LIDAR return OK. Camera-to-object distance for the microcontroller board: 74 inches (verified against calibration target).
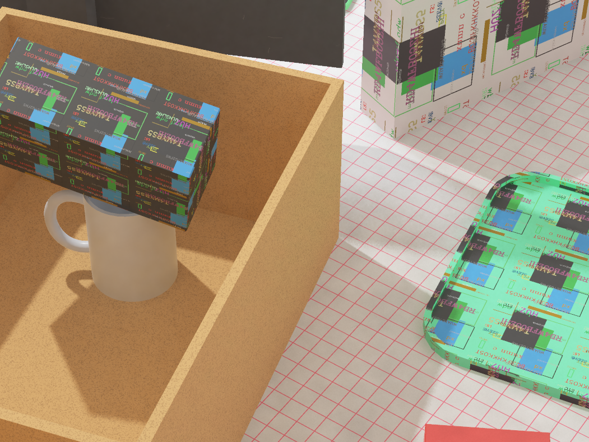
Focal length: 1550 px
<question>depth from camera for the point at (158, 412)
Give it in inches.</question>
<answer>38.1 inches</answer>
